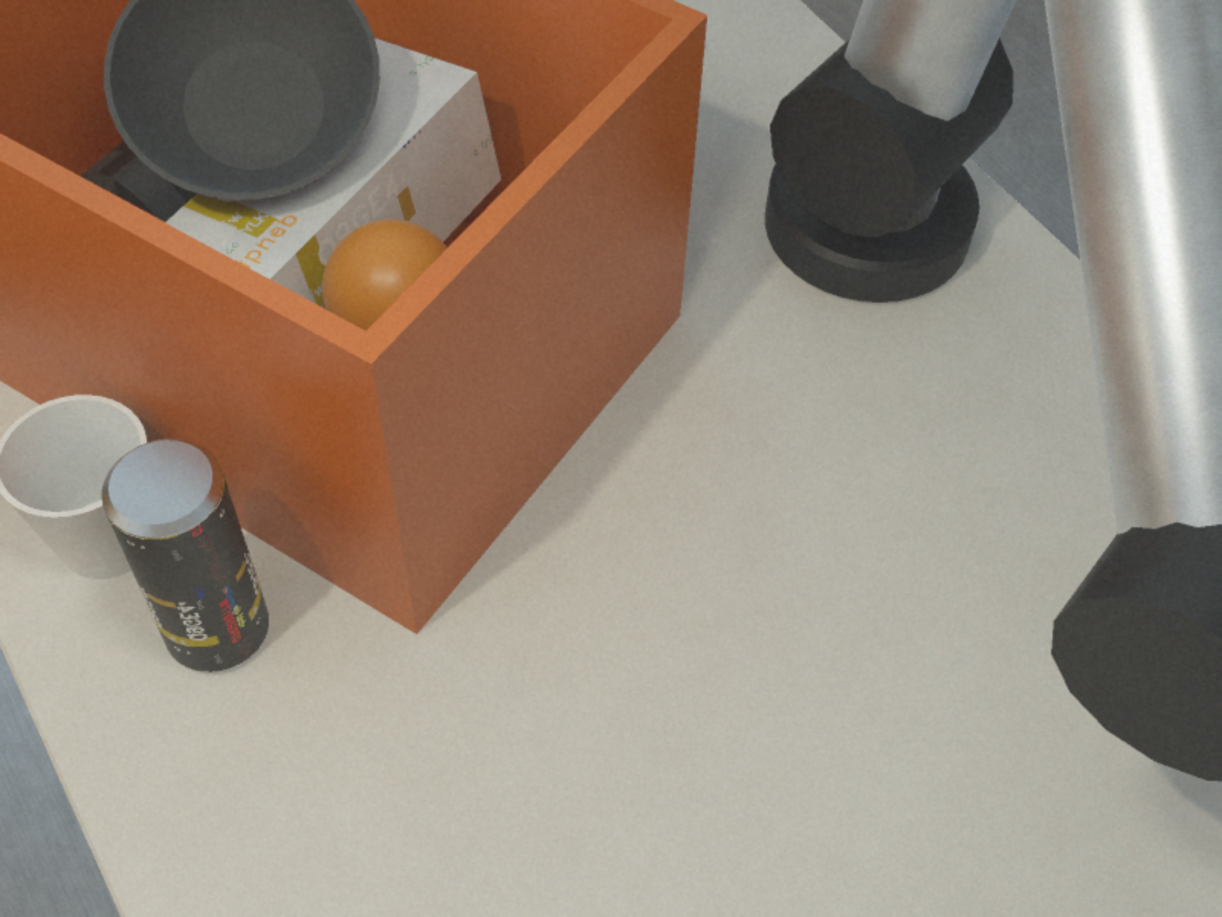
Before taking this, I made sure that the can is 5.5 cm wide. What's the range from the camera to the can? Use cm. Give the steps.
Real size = 5.5 cm (given)
Edges: (134, 574), (244, 537)
Size in the image = √((244 - 134)² + (574 - 537)²) = 116 px
Focal length ≈ 1510 px
Depth = focal length · real size / size in the image = 1510 · 5.5 / 116 = 71.6 cm
